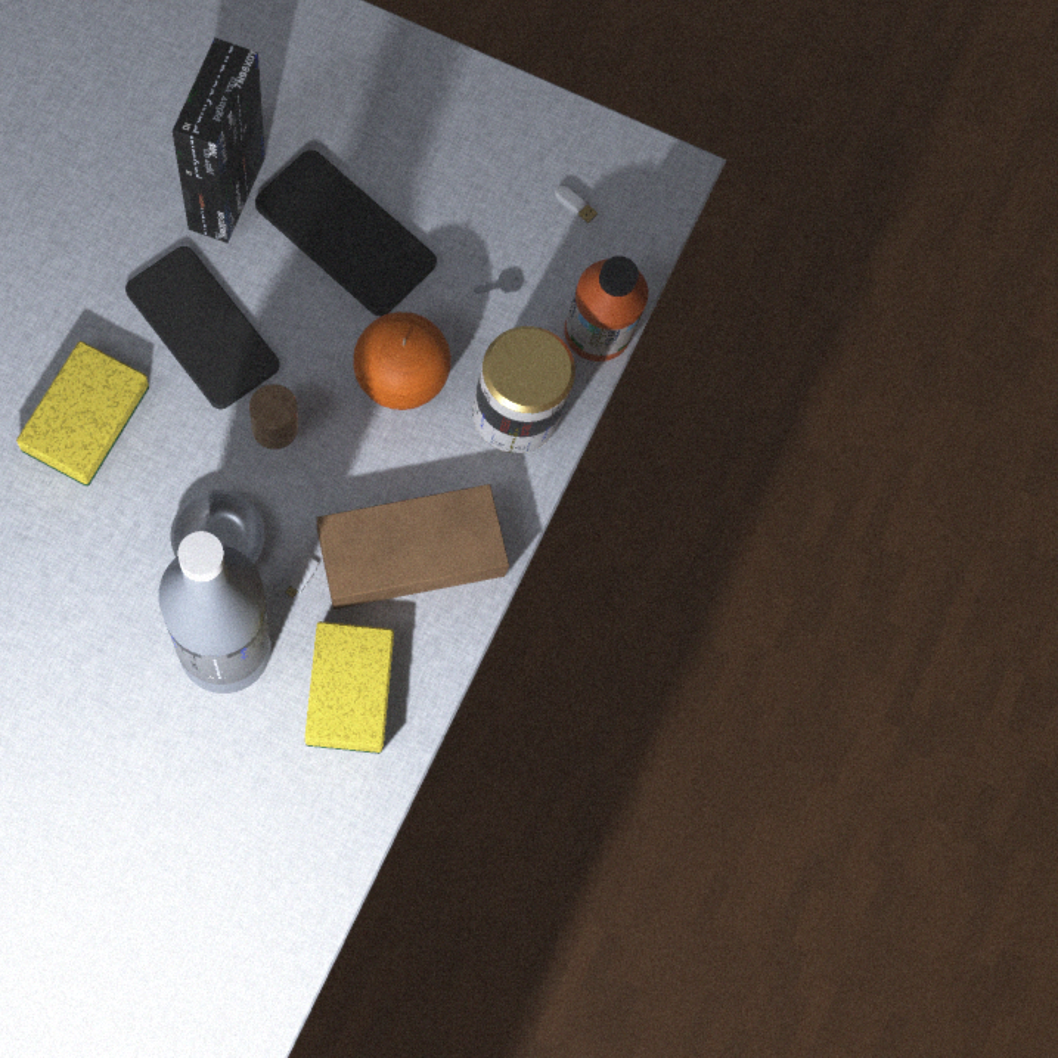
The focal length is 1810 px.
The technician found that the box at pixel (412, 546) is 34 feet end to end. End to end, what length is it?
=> That 34 feet doesn't fit this picture. I'd estimate 0.5 feet.
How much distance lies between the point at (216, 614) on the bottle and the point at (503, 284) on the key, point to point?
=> 1.5 feet
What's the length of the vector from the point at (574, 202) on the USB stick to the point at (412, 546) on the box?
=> 1.2 feet
